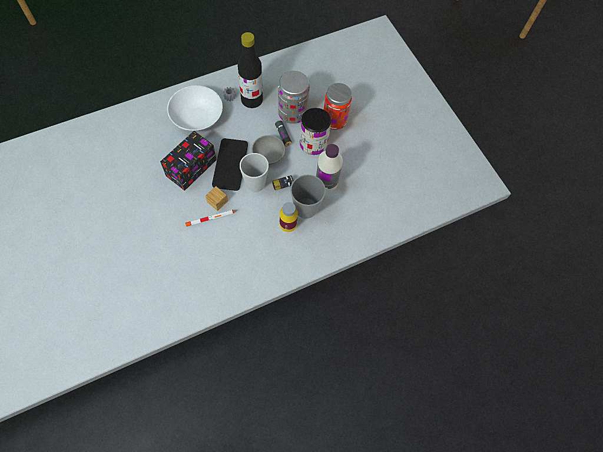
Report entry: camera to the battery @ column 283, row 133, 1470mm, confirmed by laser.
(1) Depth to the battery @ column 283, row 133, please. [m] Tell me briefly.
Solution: 1.47m from the camera.
